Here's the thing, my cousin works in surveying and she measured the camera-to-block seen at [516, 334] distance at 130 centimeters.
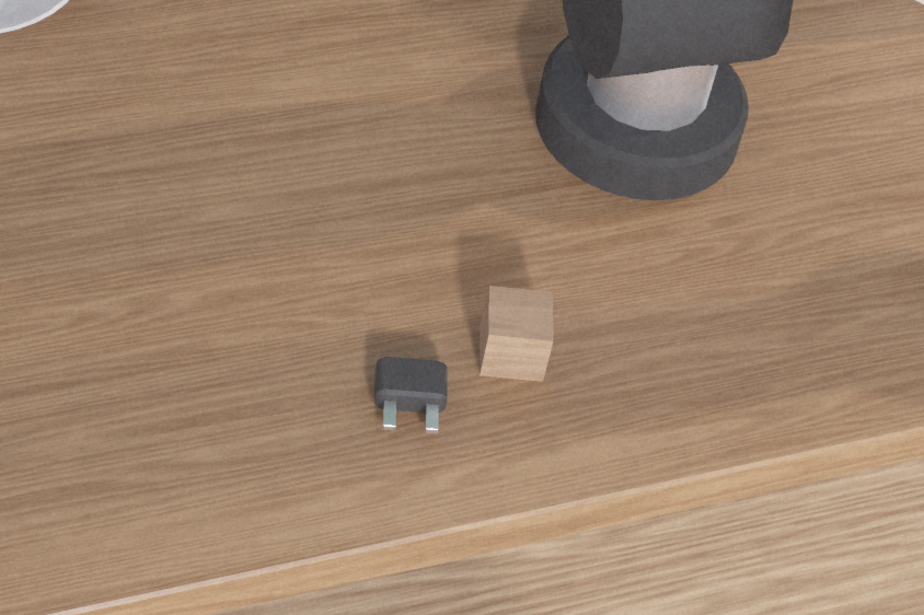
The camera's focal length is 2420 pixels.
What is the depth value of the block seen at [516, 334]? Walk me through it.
Distance from the camera ~ 130.0 cm (as stated)
No estimate is needed, so the answer is 130.0 cm.
